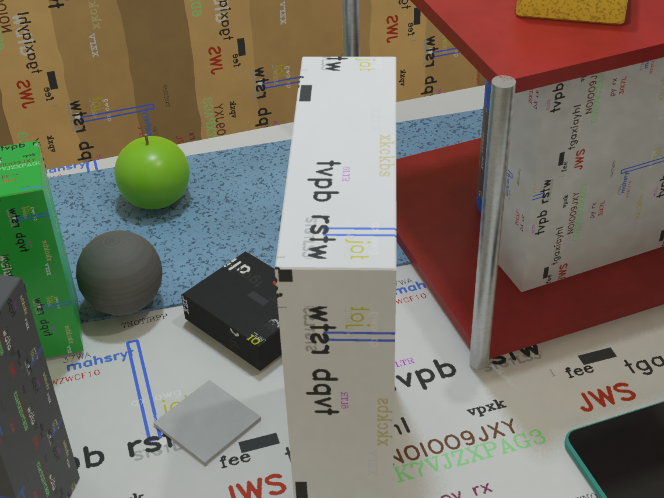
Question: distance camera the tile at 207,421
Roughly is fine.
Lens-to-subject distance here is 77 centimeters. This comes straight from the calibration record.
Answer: 77 centimeters

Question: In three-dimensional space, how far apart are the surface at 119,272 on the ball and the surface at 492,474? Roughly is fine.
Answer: 32 centimeters

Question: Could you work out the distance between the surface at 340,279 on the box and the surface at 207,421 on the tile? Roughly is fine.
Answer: 32 centimeters

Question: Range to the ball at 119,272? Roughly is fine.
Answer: 81 centimeters

